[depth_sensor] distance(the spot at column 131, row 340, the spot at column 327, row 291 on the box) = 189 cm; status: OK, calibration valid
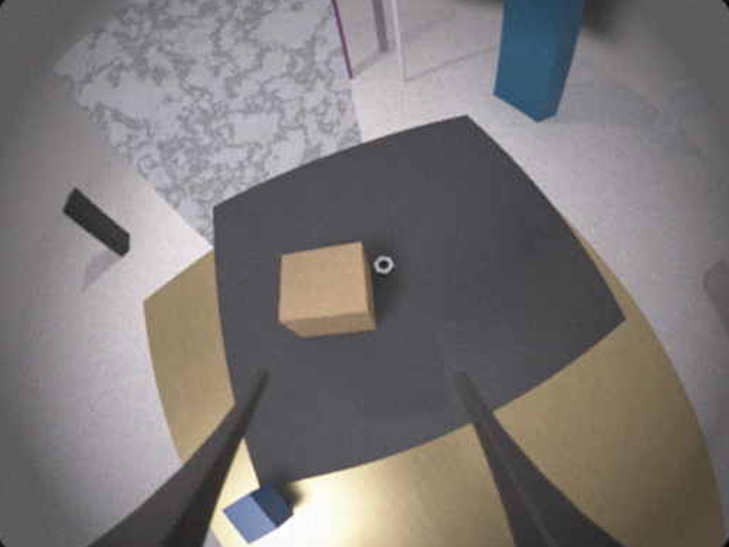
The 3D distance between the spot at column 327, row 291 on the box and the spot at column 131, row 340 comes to 189 cm.
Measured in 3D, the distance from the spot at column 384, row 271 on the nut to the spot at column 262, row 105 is 51 cm.
